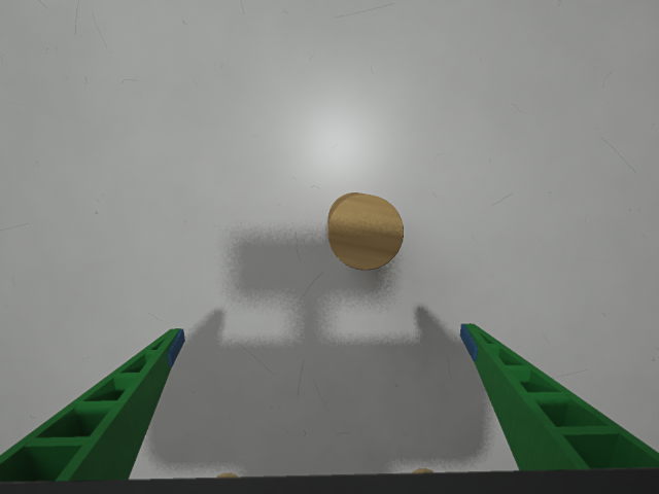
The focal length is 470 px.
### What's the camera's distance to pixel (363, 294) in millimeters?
276 mm

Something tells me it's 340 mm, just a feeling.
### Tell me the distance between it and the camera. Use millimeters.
276 mm

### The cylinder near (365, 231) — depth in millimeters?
189 mm

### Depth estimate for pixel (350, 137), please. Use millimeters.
264 mm

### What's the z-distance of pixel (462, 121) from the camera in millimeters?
264 mm

